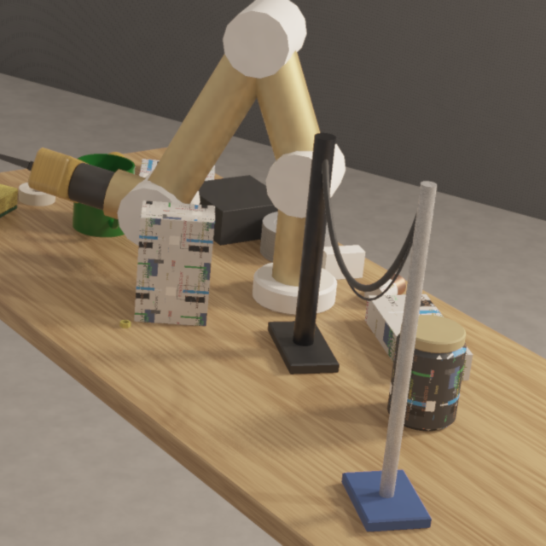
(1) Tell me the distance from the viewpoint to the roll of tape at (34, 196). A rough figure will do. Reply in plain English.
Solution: 2.4 metres from the camera.
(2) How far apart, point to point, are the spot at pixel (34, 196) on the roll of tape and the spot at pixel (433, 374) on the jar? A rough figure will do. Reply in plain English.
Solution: About 0.8 metres.
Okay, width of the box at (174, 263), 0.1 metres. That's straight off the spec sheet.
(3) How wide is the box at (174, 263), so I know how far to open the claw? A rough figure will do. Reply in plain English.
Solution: 0.1 metres wide.
